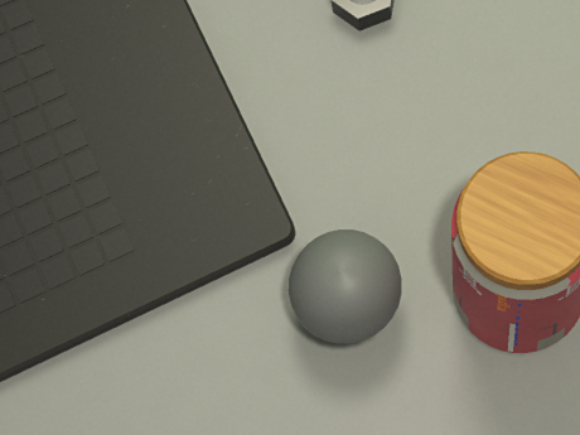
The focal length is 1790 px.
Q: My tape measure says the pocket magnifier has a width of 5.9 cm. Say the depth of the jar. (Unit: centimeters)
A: Roughly 95 cm.
